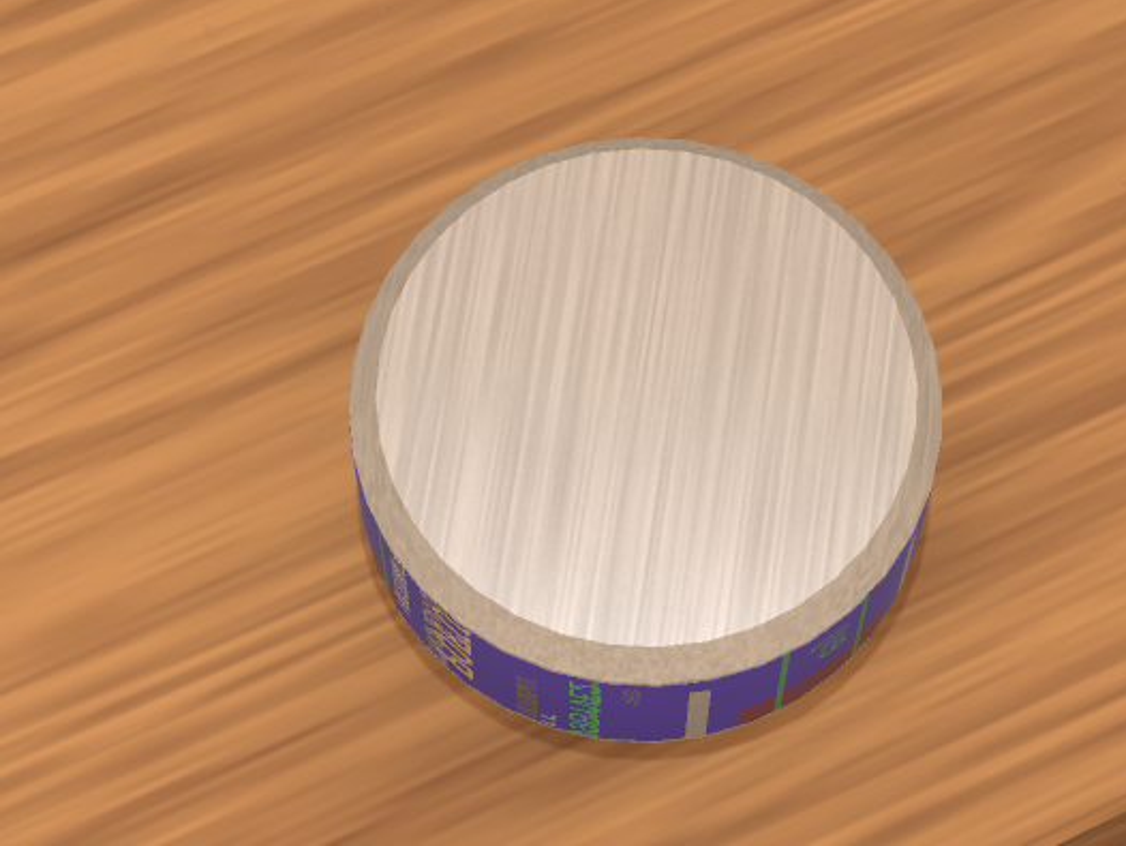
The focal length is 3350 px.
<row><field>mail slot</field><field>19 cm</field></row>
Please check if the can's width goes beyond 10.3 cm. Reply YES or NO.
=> NO
